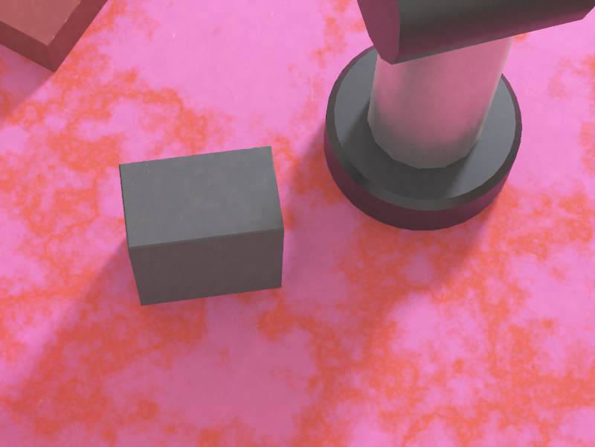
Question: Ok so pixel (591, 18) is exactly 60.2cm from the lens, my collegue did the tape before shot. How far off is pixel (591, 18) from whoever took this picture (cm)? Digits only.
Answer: 60.2

